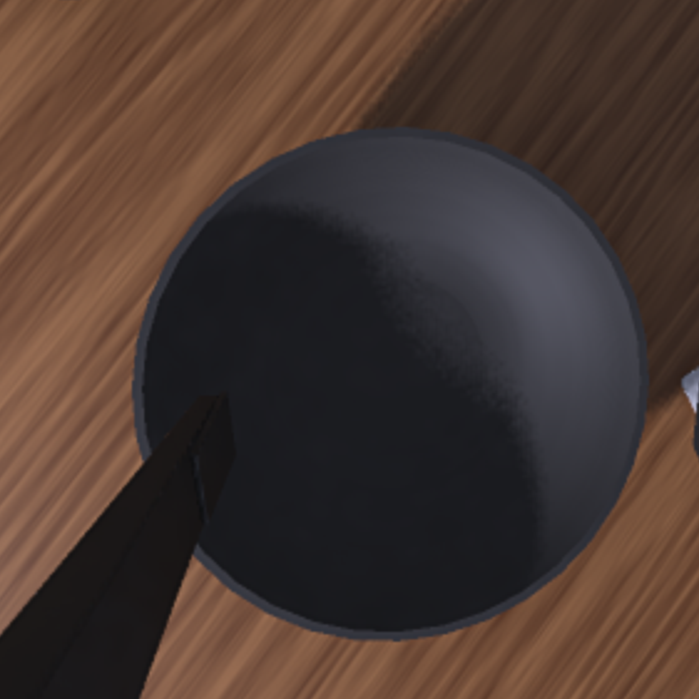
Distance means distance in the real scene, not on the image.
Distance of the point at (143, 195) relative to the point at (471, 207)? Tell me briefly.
Straight line: 11.7 centimeters.
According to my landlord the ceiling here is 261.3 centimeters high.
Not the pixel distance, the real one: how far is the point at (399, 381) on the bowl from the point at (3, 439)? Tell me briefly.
About 13.8 centimeters, straight-line.
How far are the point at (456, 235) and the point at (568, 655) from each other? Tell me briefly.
Roughly 16.8 centimeters.
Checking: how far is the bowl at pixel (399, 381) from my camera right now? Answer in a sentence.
It's about 30.3 centimeters away.
